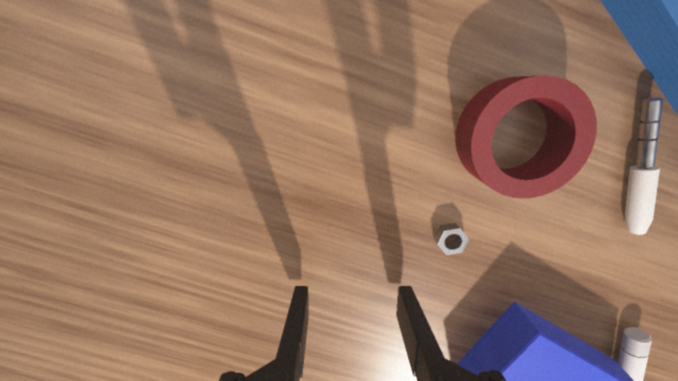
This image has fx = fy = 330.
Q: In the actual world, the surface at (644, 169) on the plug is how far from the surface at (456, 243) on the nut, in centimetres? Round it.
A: 8 cm
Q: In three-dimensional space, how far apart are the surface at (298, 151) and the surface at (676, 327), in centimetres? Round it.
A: 22 cm
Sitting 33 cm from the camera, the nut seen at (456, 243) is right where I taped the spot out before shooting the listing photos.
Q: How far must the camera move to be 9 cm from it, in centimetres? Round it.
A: 24 cm
